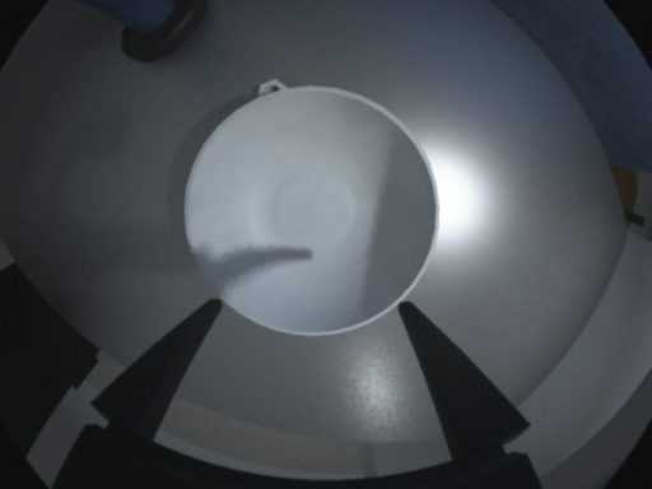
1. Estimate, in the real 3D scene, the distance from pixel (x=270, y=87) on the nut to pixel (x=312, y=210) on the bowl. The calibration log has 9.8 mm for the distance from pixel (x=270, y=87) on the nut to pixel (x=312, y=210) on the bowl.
It looks closer to 9.8 cm, so I'd double-check that 9.8 mm.
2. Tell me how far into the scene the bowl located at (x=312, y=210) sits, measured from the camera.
Approx. 16.9 cm
